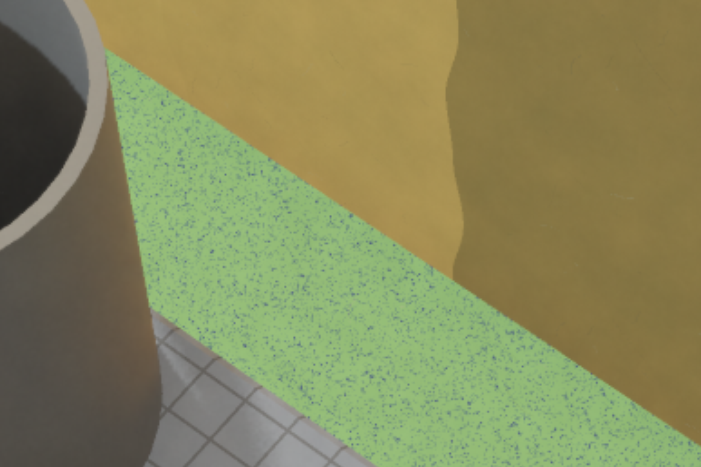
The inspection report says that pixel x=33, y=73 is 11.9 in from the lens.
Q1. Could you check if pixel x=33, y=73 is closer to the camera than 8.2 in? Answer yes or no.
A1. no

